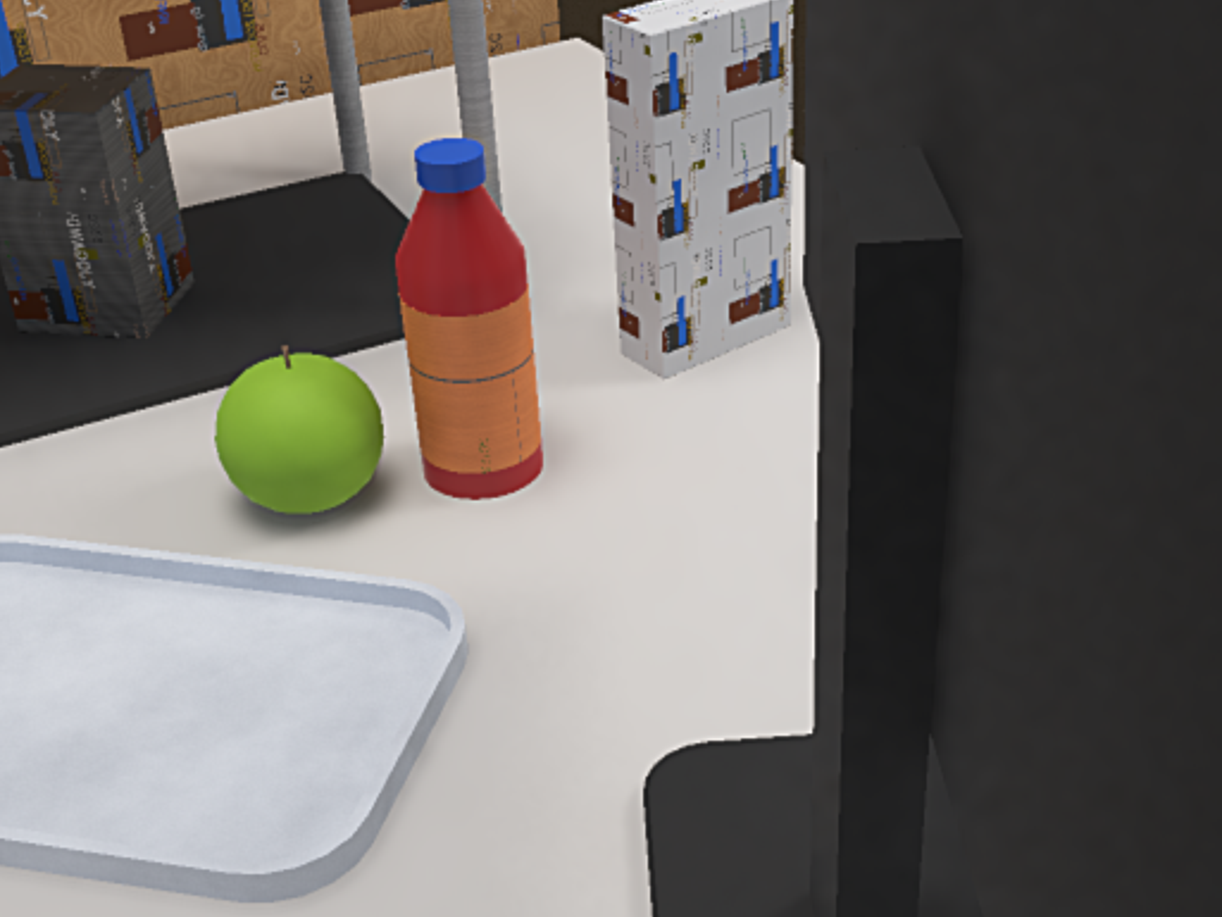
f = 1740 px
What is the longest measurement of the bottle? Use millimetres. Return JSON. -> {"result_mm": 169}
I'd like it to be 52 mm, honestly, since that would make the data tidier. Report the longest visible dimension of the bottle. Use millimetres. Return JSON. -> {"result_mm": 169}
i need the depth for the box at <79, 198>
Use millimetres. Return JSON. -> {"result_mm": 898}
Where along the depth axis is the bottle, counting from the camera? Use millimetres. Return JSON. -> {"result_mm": 769}
